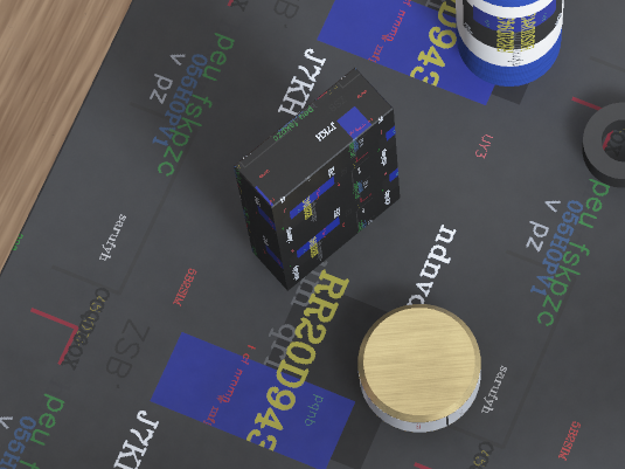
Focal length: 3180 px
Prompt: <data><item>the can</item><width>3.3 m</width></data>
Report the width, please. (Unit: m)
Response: 3.3 m can't be right. It looks like about 0.08 m.

